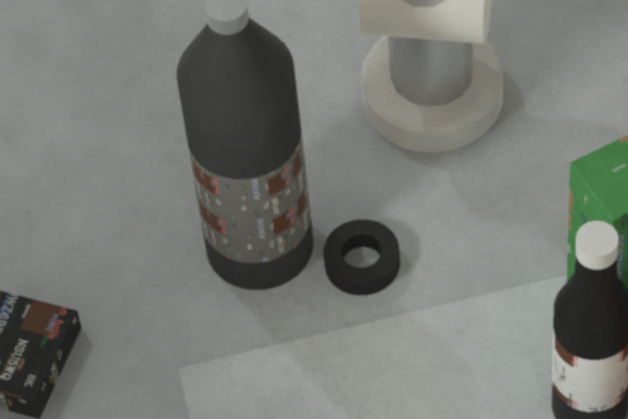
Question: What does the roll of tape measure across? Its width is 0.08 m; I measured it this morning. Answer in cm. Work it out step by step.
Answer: Physical size ~ 8.0 cm (from the question)
So the width is 8.0 cm.
